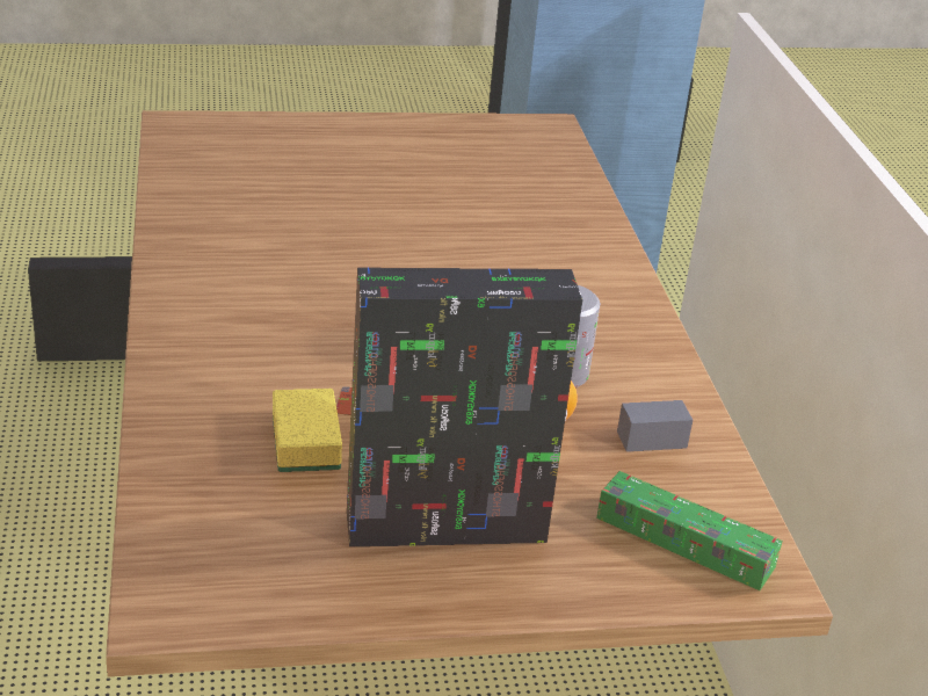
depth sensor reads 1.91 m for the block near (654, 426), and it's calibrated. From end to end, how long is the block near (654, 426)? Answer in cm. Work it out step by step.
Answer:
Distance from the camera ≈ 191.0 cm (your figure)
Endpoints: (617, 427), (691, 424)
Apparent span = √((691 - 617)² + (427 - 424)²) = 74 px
Focal length ≈ 1440 px
True span = distance from the camera · apparent span / focal length = 191.0 · 74 / 1440 = 9.8 cm
